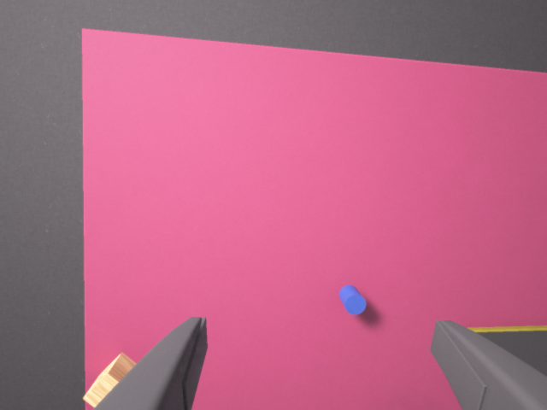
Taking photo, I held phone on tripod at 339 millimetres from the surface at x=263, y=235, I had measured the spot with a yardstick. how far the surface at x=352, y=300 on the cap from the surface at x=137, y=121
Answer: around 268 millimetres
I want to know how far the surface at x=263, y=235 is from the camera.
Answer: 339 millimetres
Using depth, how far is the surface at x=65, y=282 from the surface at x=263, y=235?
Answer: around 1038 millimetres
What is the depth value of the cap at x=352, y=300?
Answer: around 328 millimetres
